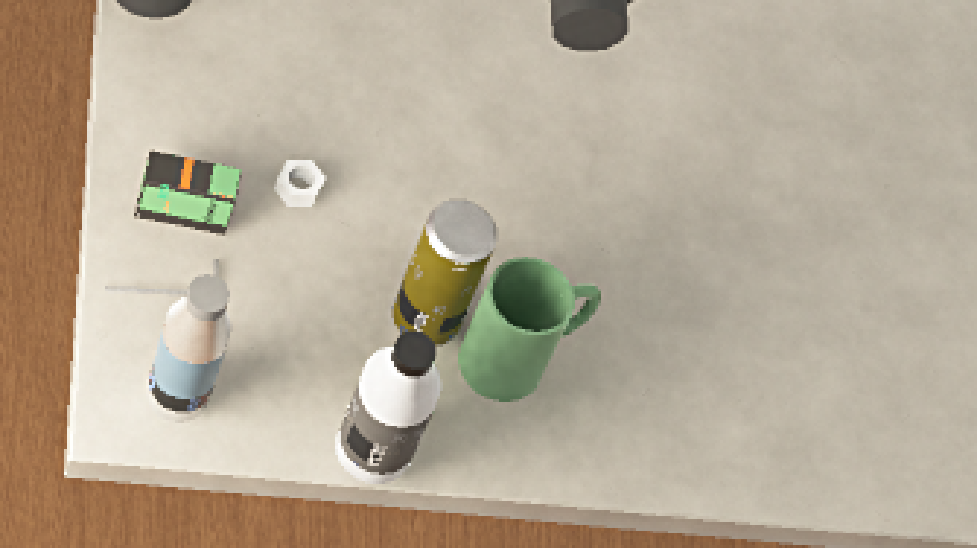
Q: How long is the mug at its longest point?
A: 0.4 ft end to end.
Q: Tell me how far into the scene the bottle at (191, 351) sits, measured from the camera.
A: The camera is 7.9 ft from the bottle at (191, 351).
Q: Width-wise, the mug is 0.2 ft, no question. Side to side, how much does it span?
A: 0.2 ft
